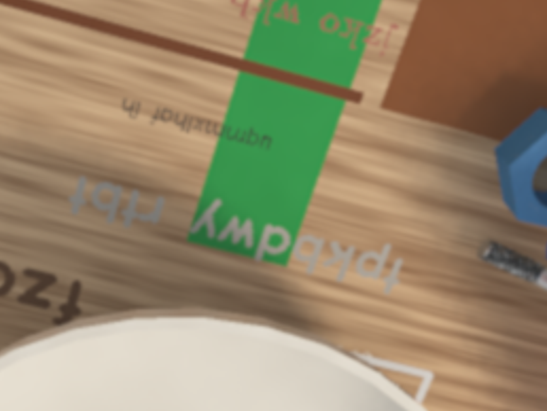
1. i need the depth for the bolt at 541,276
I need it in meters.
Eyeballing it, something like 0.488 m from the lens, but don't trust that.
0.295 m.
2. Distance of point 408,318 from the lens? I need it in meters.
0.305 m.
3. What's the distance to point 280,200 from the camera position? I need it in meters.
0.289 m.
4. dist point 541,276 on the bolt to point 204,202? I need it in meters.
0.09 m.
